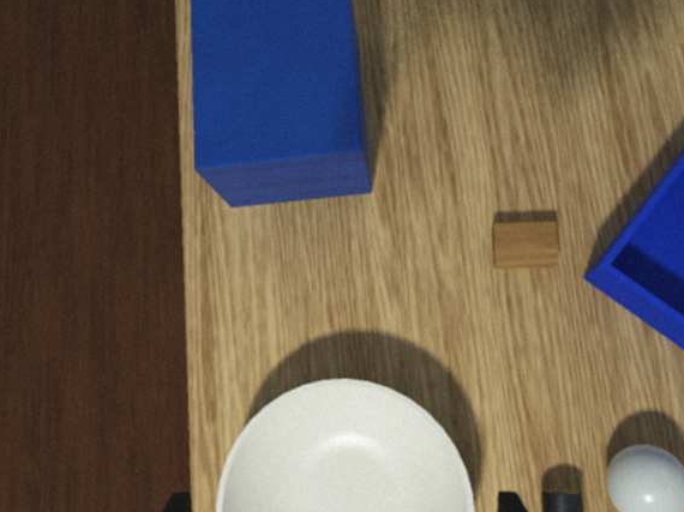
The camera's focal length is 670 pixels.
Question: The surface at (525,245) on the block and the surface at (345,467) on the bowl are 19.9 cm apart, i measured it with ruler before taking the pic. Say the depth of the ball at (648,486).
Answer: about 40.7 cm

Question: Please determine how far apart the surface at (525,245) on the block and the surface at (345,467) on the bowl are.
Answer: 19.9 cm

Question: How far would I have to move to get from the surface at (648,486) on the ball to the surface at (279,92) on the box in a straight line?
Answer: about 33.2 cm

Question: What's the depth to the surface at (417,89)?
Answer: about 52.6 cm

